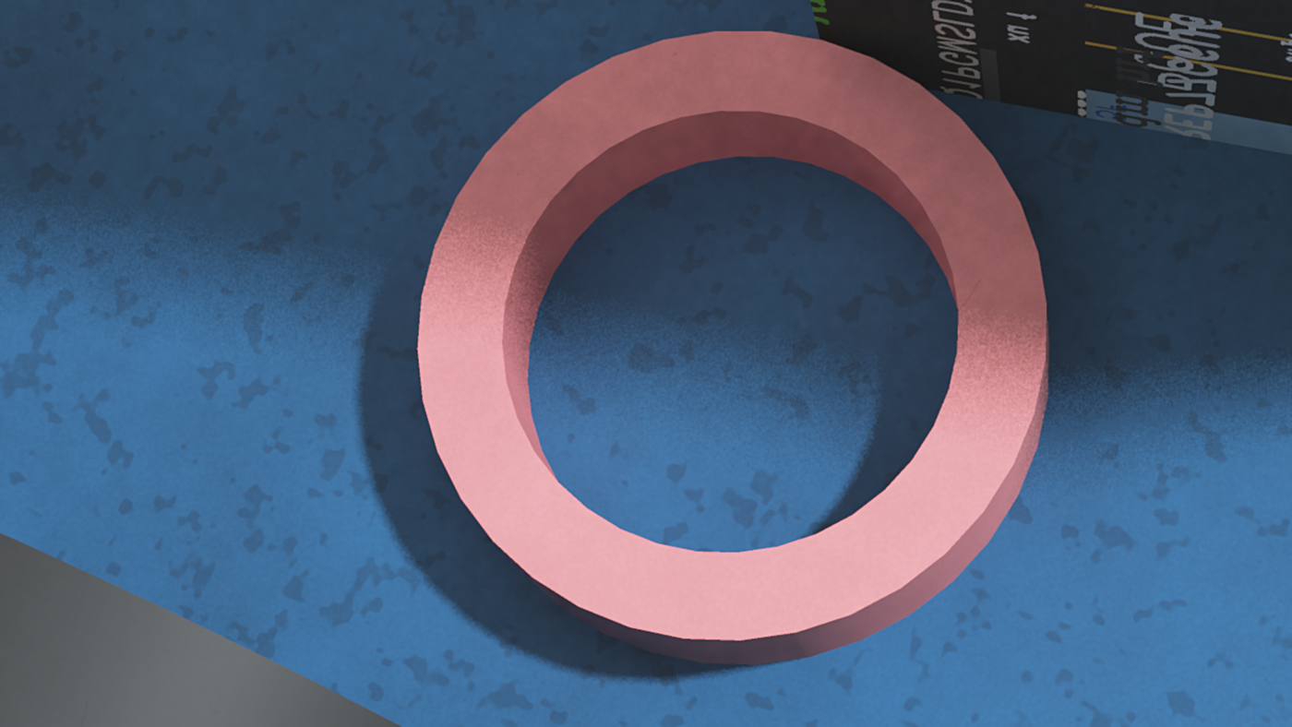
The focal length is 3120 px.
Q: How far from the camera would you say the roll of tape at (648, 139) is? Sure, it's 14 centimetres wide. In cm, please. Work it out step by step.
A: Real size ≈ 14.0 cm (as stated)
Endpoints: (491, 538), (990, 153)
Size in the image = √((990 − 491)² + (538 − 153)²) = 630 px
Depth = focal length × real size ÷ size in the image = 3120 × 14.0 ÷ 630 = 69.3 cm
